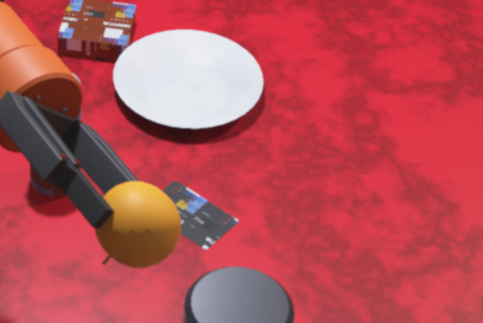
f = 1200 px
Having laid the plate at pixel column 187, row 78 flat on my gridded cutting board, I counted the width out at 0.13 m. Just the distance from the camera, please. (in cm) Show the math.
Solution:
Actual size = 13.0 cm (as stated)
Endpoints: (113, 78), (261, 78)
Apparent size = 261 - 113 = 148 px
Depth = focal length · actual size / apparent size = 1200 · 13.0 / 148 = 105.4 cm
